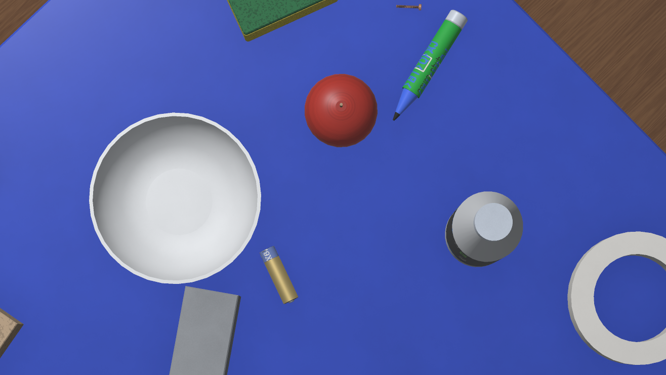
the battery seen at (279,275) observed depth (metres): 1.56
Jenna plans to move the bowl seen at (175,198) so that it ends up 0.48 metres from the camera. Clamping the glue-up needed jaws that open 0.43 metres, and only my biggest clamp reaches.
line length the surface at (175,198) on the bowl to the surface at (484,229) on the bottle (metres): 0.3
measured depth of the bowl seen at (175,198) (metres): 1.57
